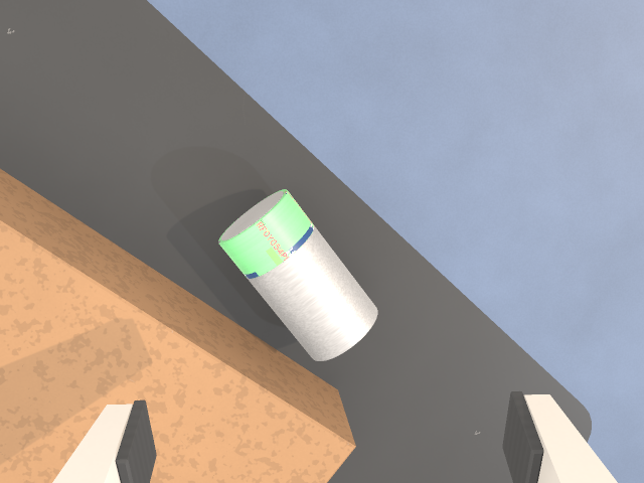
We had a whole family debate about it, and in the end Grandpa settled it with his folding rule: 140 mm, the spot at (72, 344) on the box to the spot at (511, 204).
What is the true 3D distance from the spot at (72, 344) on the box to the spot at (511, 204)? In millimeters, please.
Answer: 140
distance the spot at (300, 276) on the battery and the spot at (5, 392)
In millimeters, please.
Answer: 83
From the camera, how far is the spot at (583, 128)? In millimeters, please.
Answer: 224
